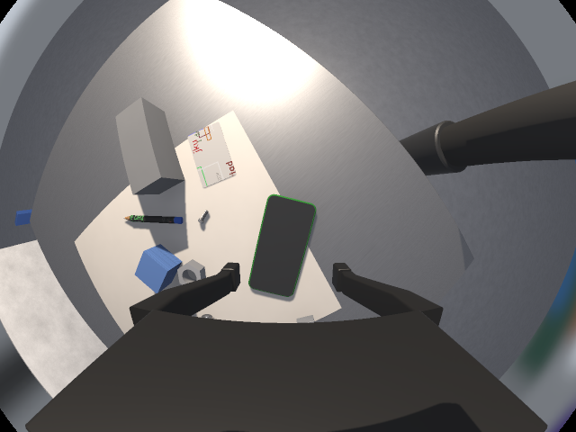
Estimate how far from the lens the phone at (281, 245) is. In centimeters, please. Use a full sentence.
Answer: The z-distance from the camera to the phone at (281, 245) is 29.6 cm.
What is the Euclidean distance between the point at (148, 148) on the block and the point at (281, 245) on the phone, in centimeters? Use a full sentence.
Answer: As the crow flies, the point at (148, 148) on the block to the point at (281, 245) on the phone is 22.1 cm.
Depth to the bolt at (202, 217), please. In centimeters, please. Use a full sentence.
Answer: The camera is separated from the bolt at (202, 217) by 29.3 cm.
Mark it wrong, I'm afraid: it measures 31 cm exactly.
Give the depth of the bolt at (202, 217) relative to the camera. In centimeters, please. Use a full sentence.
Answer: The z-distance from the camera to the bolt at (202, 217) is 31 cm.
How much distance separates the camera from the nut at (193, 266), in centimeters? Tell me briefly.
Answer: The nut at (193, 266) sits 30.3 cm from the camera.
